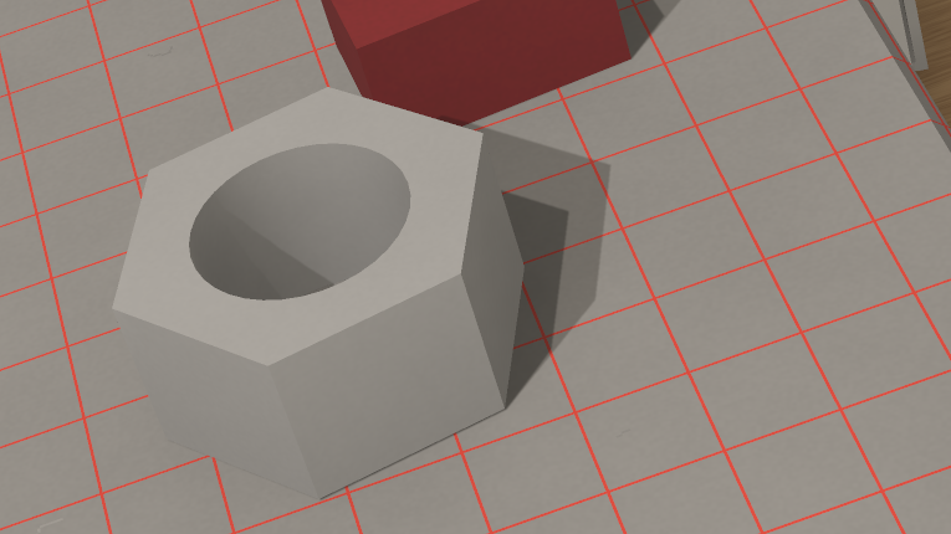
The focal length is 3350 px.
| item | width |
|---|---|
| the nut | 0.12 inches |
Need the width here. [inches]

It looks closer to 1.7 inches, so I'd double-check that 0.12 inches.

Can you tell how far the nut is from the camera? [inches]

13.6 inches.

